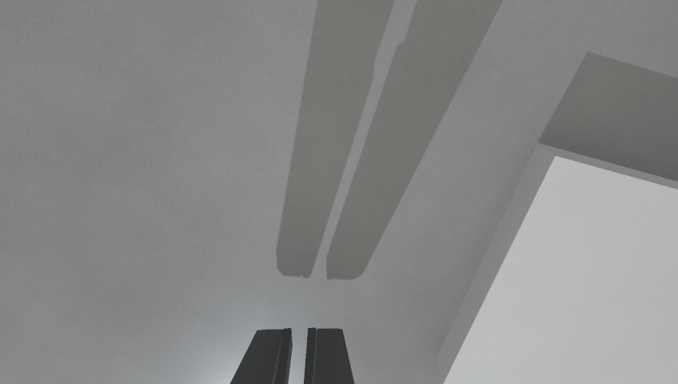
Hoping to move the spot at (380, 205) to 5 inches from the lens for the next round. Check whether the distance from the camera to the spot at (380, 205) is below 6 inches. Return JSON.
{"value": true}
